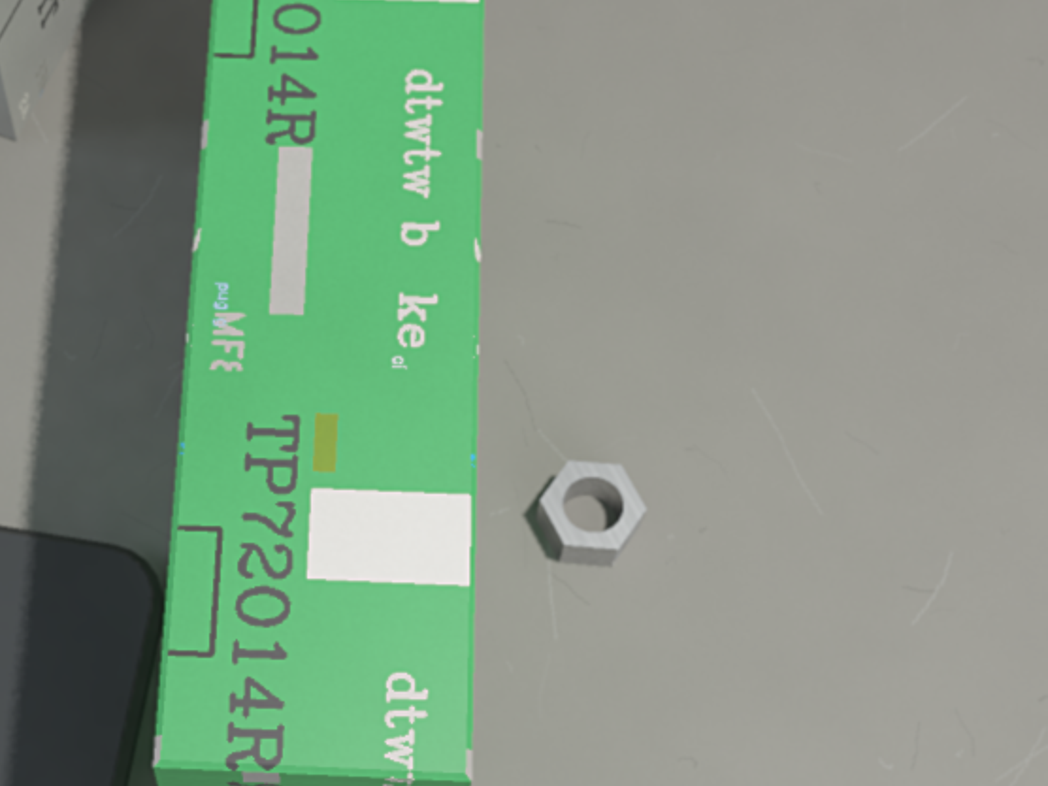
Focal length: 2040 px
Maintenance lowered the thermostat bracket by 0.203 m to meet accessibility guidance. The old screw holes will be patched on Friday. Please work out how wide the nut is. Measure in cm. Roughly 1.7 centimeters.
